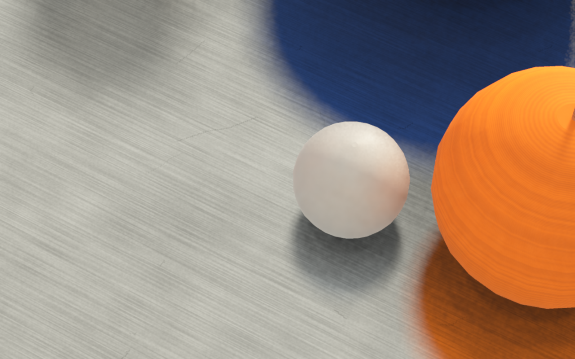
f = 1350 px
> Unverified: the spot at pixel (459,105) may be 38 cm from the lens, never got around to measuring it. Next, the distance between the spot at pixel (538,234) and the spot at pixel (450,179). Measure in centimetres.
Around 3.4 cm.
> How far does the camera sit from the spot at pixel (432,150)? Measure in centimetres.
Around 49.3 cm.
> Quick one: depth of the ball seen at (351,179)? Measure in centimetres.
Around 44 cm.
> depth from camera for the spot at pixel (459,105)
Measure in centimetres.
Around 50.5 cm.
